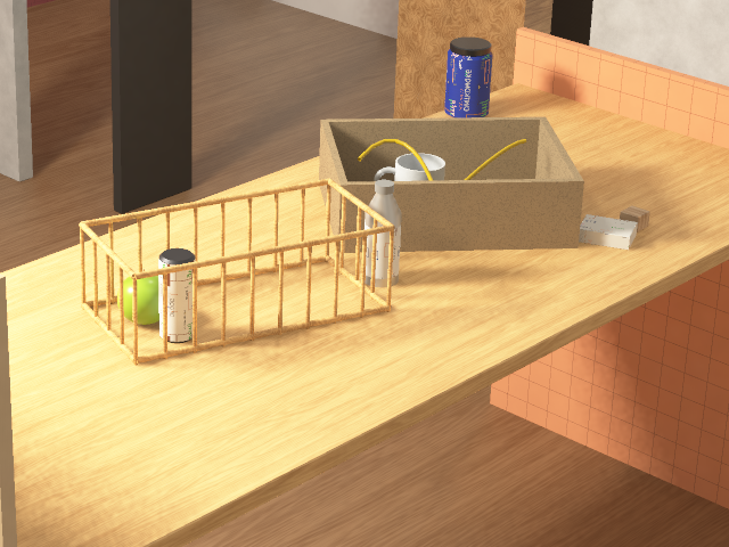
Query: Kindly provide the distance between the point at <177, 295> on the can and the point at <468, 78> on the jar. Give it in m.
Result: 1.09 meters
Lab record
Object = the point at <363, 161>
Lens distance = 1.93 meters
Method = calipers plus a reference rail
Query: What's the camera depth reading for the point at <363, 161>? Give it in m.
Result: 1.93 meters
